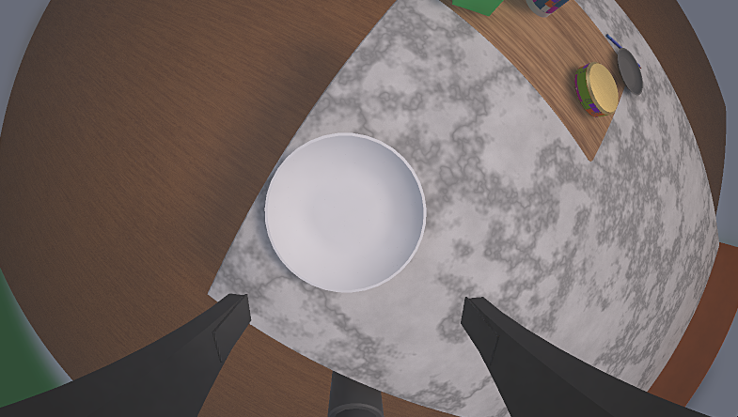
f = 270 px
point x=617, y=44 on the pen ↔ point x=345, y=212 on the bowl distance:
59 centimeters.
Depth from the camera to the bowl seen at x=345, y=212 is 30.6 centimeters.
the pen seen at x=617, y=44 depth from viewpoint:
28.7 centimeters.
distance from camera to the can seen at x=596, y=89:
26.8 centimeters.
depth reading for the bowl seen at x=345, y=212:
30.6 centimeters.
